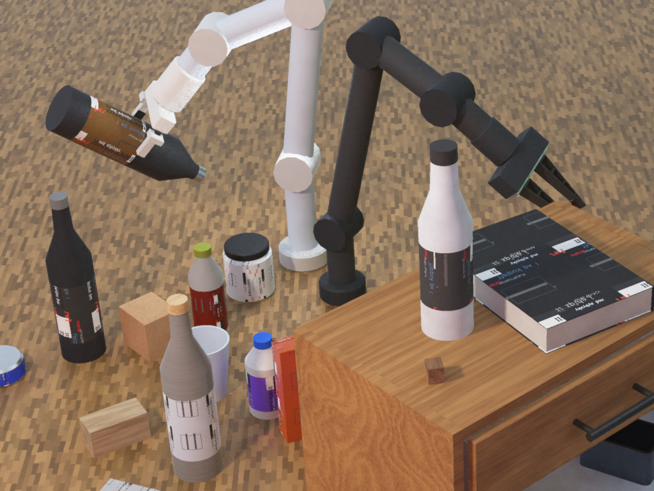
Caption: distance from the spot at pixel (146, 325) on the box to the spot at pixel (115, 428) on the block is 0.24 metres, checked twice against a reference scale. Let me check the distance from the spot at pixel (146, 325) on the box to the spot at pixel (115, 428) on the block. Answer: 0.24 metres
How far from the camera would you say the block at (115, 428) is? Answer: 2.34 metres
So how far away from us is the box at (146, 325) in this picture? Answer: 2.53 metres
